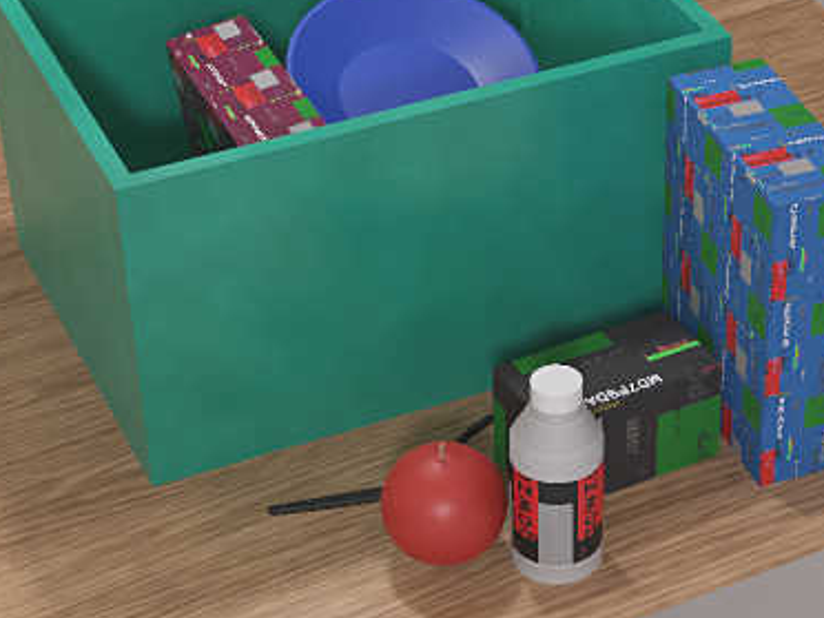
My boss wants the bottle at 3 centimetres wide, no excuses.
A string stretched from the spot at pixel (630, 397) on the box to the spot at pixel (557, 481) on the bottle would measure 10 centimetres.
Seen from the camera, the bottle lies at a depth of 151 centimetres.
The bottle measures 5 centimetres across.
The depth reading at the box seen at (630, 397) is 159 centimetres.
